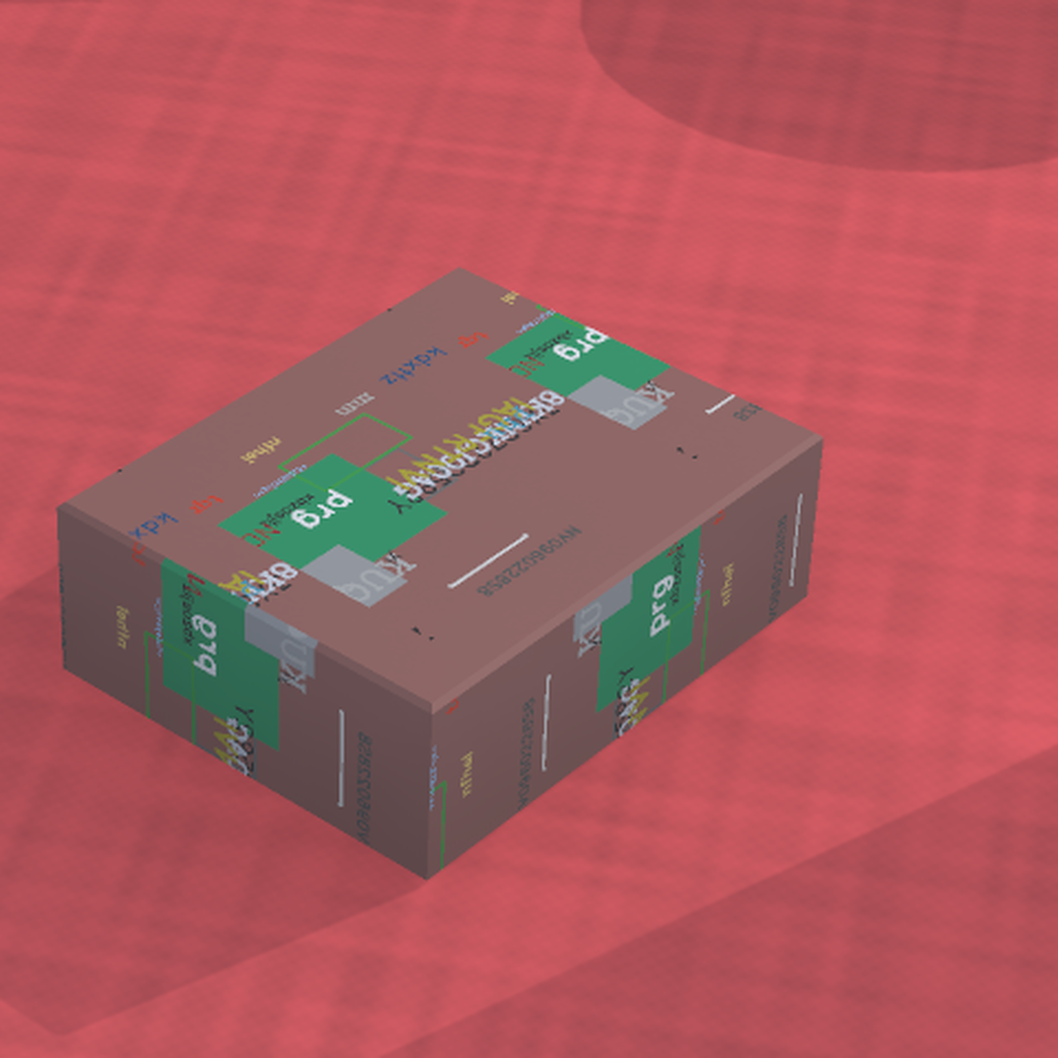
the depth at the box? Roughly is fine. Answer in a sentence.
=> I'd estimate 47cm.
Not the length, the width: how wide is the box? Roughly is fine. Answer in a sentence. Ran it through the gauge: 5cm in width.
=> The answer is 5cm.
